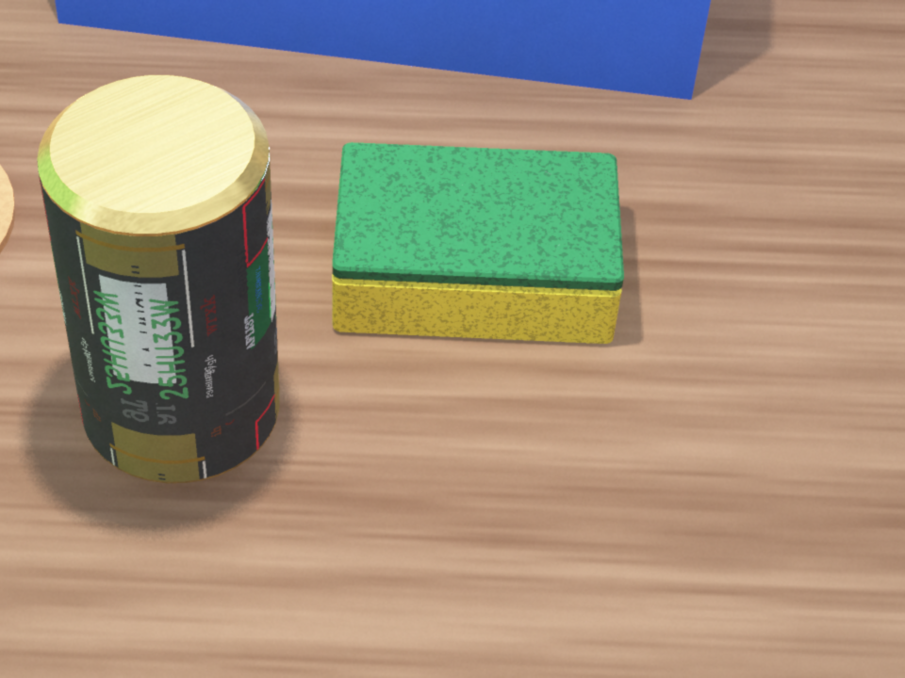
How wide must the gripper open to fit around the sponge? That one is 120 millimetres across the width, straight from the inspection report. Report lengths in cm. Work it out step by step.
True size = 12.0 cm (as stated)
So the width is 12.0 cm.
